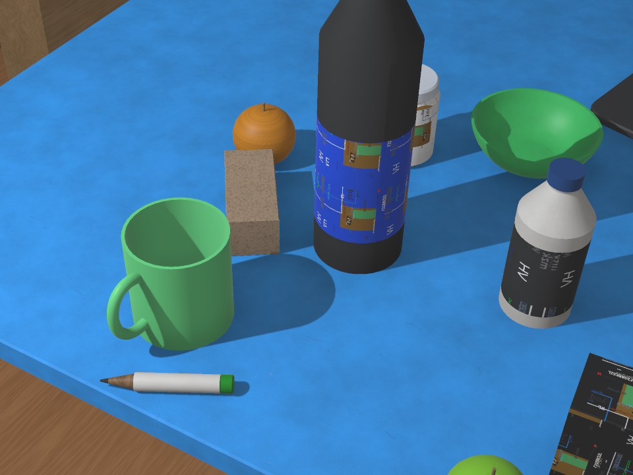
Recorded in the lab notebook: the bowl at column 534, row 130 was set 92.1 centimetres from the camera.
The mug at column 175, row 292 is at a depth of 67.4 centimetres.
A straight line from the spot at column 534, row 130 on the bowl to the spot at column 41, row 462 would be 83.1 centimetres long.
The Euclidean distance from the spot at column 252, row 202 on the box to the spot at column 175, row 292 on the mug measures 13.7 centimetres.
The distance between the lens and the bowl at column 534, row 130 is 92.1 centimetres.
